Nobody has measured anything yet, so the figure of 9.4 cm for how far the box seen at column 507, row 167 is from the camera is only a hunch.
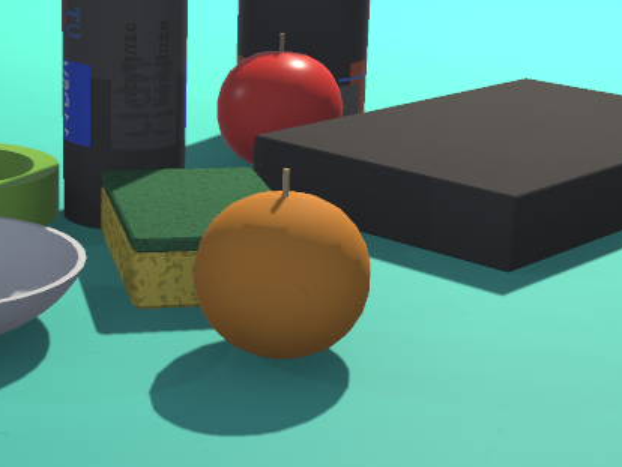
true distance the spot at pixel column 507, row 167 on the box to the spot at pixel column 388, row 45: 56.4 cm.
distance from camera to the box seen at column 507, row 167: 71.5 cm.
